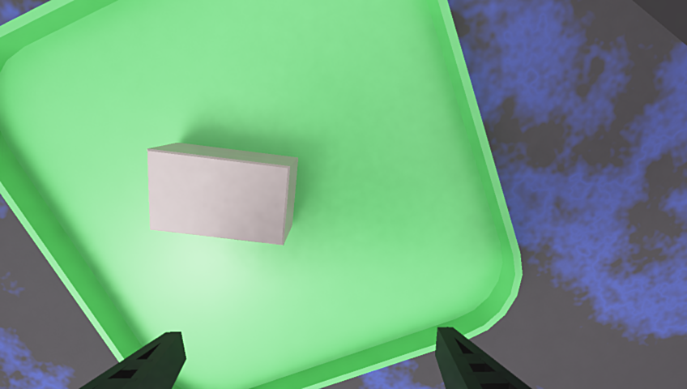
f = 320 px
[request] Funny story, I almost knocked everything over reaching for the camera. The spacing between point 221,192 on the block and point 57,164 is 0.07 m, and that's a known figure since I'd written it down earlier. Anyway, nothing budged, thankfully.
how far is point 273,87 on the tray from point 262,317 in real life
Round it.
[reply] 0.09 m
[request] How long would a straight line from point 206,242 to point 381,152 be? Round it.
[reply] 0.08 m
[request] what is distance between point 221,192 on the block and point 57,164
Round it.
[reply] 0.07 m
